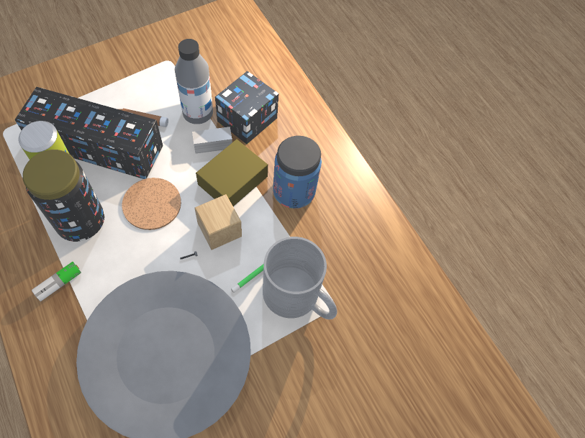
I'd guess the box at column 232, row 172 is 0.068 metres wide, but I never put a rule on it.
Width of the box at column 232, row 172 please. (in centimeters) 9.5 centimeters
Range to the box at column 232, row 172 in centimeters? 80.1 centimeters
